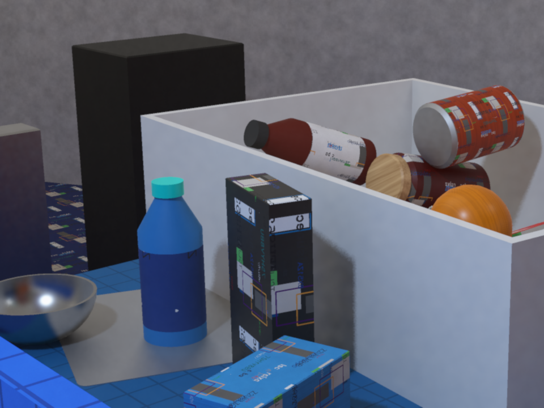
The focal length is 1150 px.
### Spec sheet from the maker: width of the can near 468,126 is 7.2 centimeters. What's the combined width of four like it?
It works out to 28.8 centimeters.

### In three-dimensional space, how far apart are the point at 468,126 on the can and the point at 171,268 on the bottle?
I get 36.8 centimeters.

